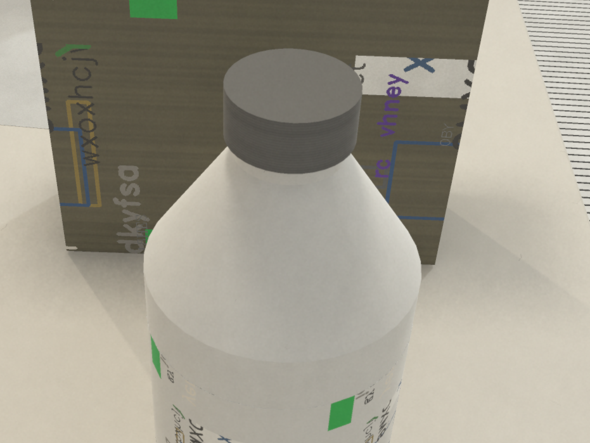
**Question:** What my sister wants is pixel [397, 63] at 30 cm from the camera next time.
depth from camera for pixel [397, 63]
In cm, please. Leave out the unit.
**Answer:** 34.2

